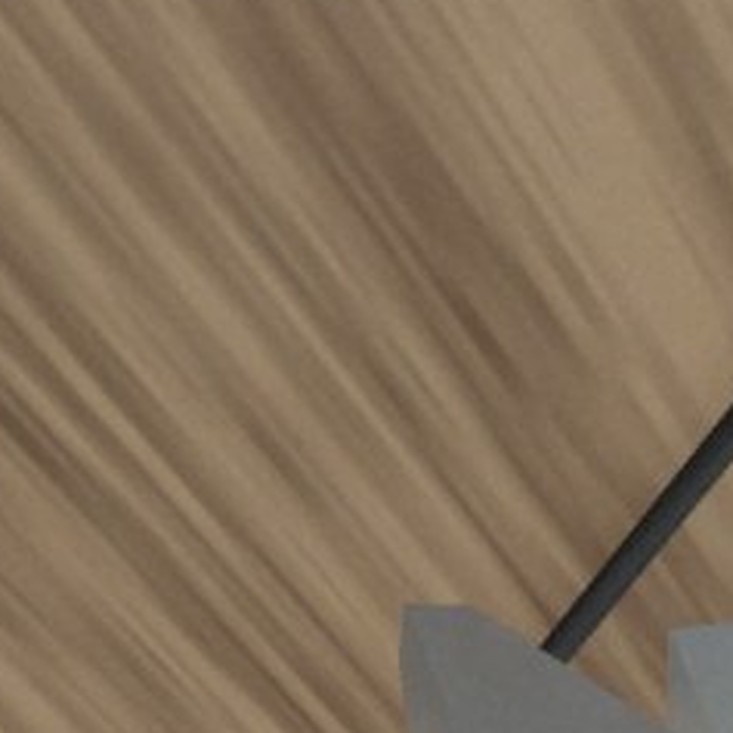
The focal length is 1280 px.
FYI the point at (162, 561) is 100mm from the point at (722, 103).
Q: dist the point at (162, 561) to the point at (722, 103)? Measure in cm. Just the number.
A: 10
